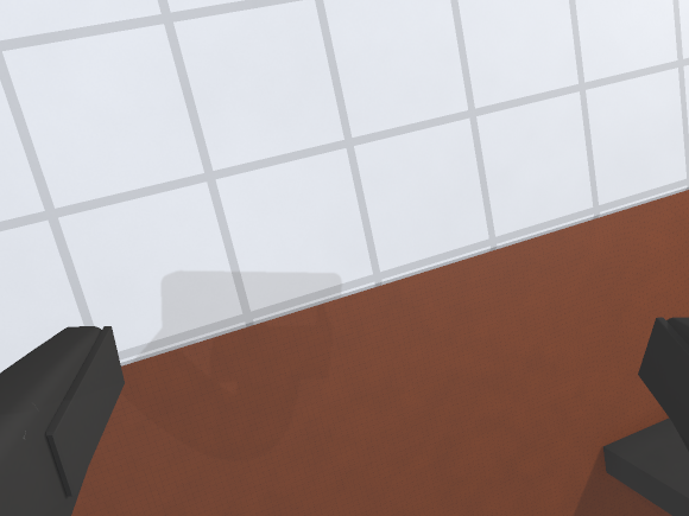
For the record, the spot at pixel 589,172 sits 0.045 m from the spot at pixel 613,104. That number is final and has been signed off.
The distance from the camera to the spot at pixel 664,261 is 1.831 m.
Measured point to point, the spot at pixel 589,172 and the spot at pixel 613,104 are 0.045 m apart.
